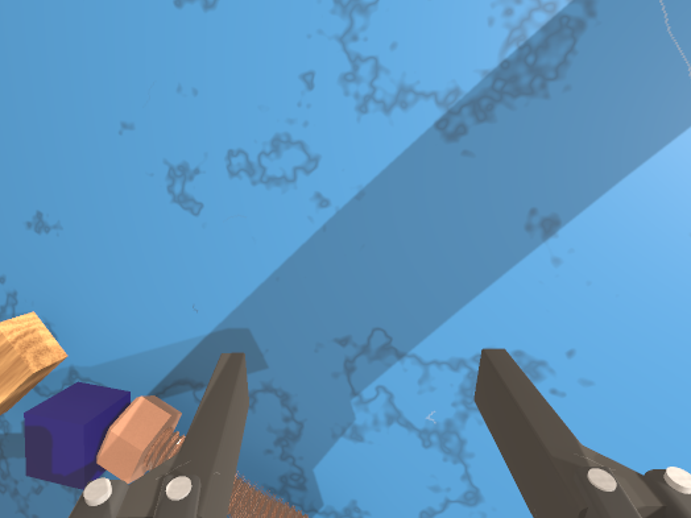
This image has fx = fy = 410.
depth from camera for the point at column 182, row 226 7.4 inches, roughly.
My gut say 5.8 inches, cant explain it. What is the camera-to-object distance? Roughly 7.4 inches.
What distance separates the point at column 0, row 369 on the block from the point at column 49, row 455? 1.9 inches
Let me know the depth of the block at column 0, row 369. 7.5 inches or so.
